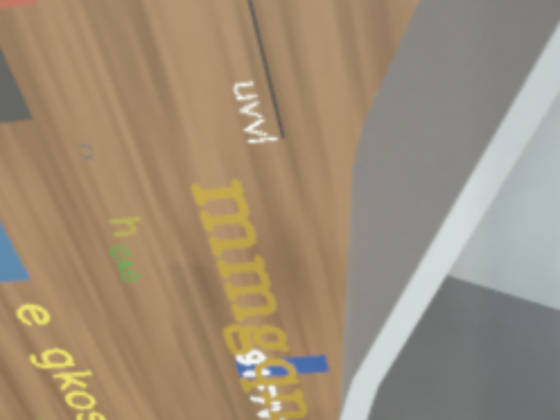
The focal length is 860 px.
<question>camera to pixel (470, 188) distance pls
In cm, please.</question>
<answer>9.7 centimetres</answer>
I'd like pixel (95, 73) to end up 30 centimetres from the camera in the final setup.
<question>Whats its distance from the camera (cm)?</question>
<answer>17 centimetres</answer>
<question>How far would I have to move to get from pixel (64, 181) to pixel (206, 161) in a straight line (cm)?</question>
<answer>3.2 centimetres</answer>
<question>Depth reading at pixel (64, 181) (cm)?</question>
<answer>18.8 centimetres</answer>
